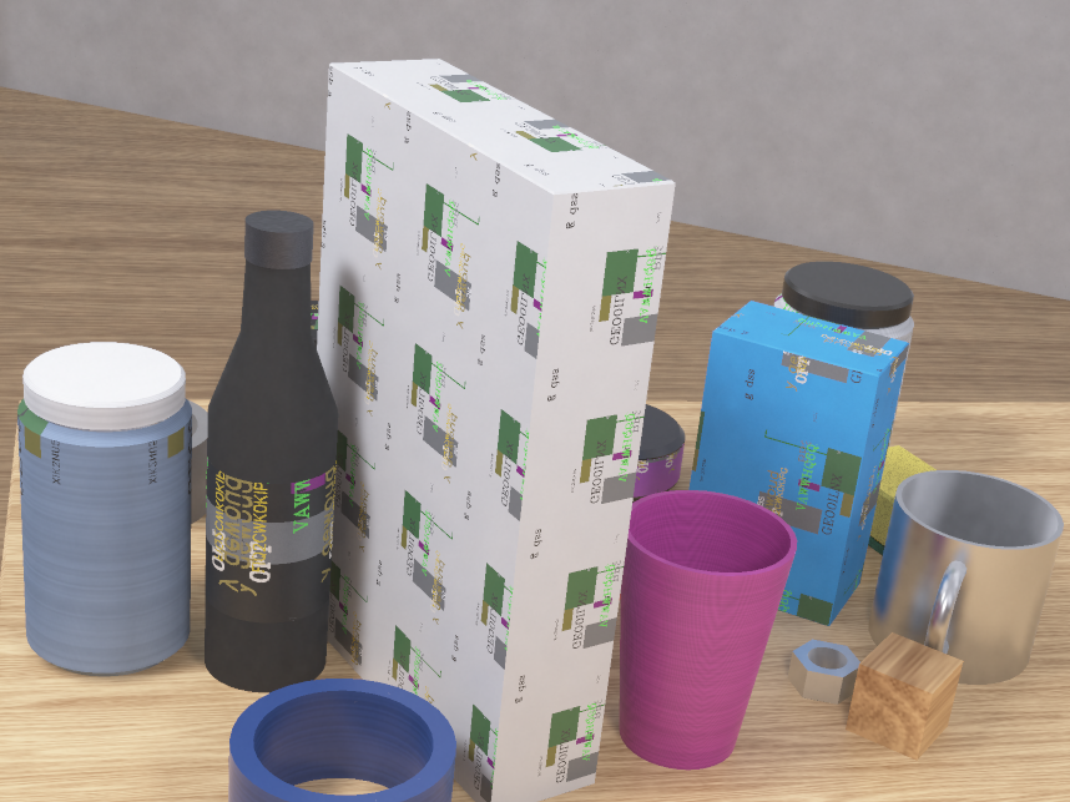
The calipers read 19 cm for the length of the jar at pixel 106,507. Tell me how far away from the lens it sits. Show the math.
Physical size ≈ 19.0 cm (as stated)
Opposite edges: (104, 342), (104, 675)
Size in the image = 675 - 342 = 333 px
Focal length ≈ 1750 px
Distance = focal length · physical size / size in the image = 1750 · 19.0 / 333 = 99.8 cm
